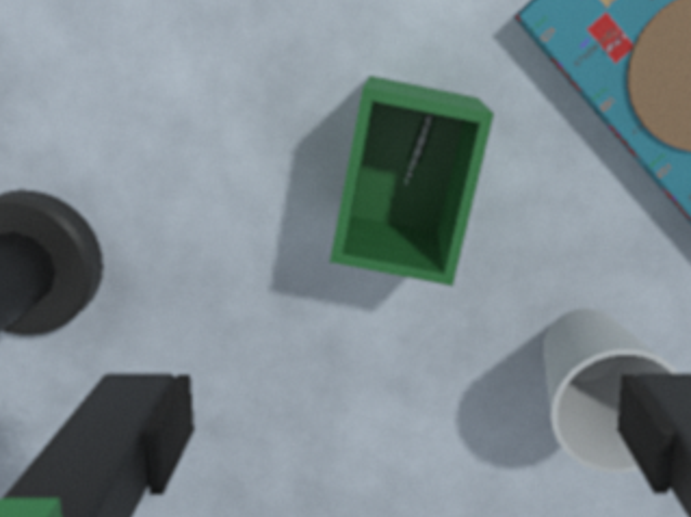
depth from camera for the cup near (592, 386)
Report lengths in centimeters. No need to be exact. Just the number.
45
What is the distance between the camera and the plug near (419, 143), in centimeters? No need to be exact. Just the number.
41
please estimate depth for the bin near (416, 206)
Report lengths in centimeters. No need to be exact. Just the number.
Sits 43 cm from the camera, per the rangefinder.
43
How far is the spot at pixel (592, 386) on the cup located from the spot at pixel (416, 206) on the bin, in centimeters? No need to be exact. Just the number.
16
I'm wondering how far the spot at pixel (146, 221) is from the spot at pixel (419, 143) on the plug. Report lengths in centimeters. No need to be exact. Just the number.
18
